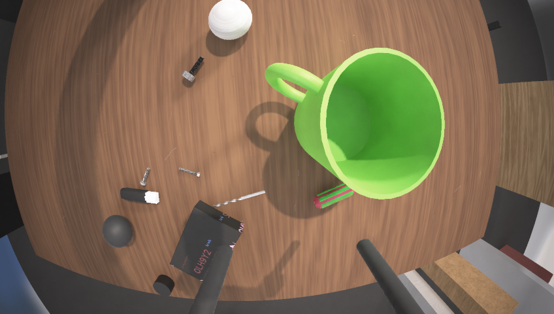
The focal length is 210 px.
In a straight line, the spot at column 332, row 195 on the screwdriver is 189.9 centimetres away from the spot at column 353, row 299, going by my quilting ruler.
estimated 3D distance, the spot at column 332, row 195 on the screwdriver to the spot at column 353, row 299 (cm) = 189.9
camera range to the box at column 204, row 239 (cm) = 24.2
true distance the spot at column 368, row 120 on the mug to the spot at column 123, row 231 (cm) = 36.6
